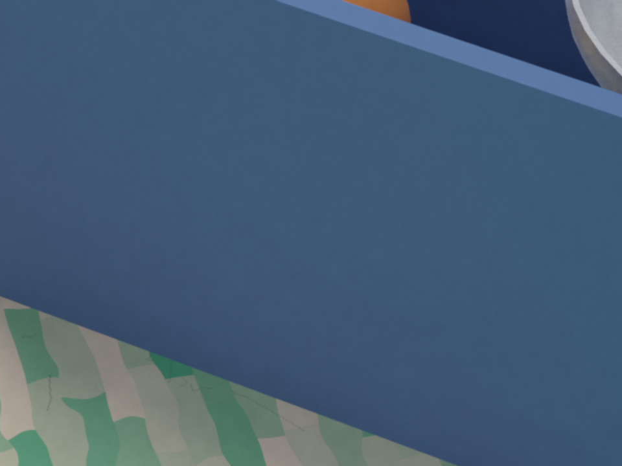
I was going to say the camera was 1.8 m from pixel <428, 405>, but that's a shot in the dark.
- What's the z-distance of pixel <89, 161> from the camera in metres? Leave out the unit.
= 0.896
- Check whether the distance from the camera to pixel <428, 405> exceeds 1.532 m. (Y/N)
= N
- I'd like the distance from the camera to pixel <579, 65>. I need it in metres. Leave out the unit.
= 1.132
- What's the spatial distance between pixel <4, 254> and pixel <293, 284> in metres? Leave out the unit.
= 0.144
